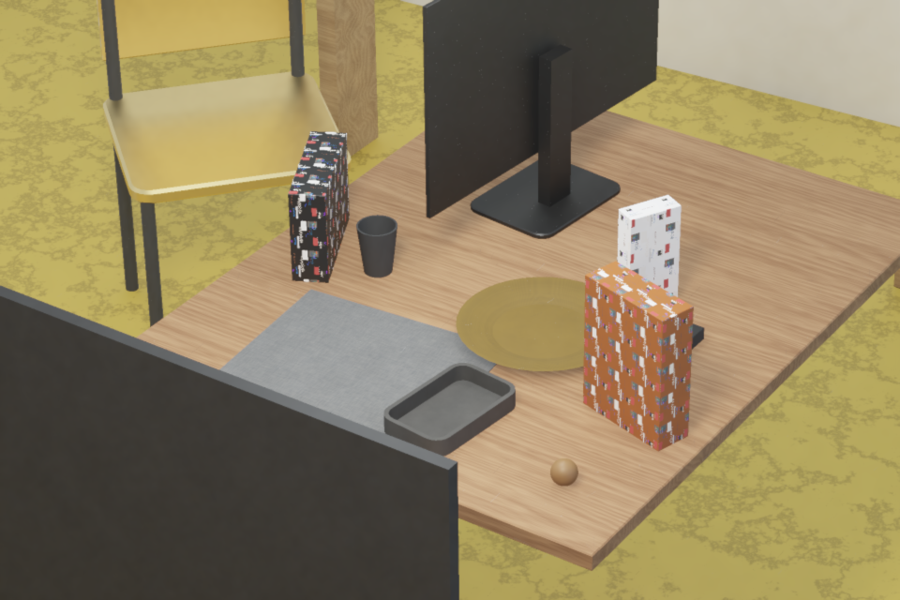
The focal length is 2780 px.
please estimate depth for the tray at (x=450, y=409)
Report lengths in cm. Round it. about 410 cm
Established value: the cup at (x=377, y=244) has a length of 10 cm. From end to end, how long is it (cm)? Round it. 10 cm
